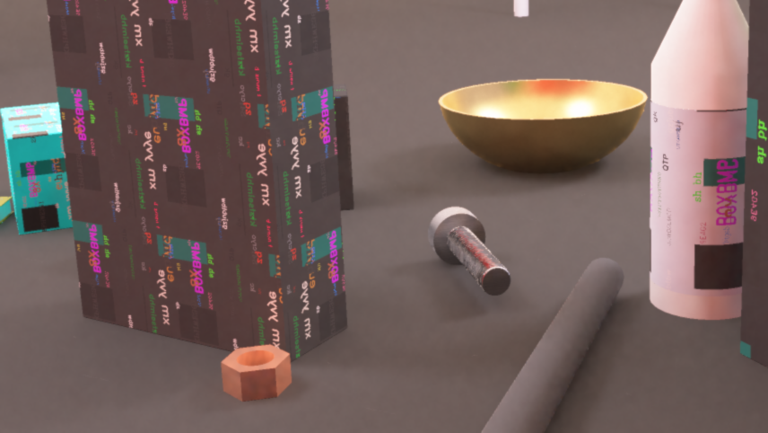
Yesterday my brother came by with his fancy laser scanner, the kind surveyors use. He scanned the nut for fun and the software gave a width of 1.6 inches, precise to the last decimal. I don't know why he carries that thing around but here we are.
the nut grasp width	1.6 inches
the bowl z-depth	43 inches
